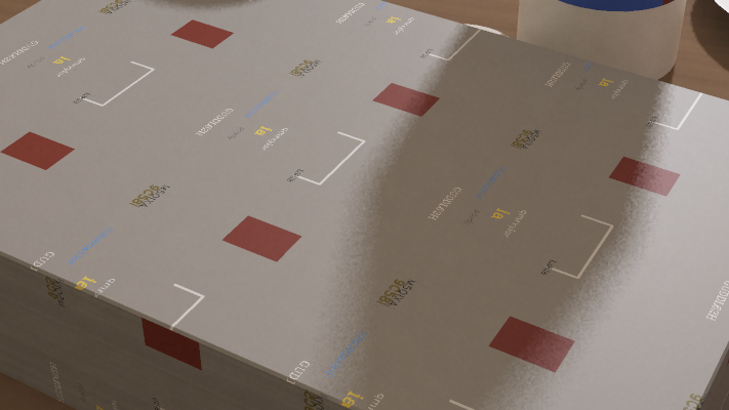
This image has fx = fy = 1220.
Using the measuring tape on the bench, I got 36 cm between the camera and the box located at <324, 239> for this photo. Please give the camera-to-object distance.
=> 36 cm
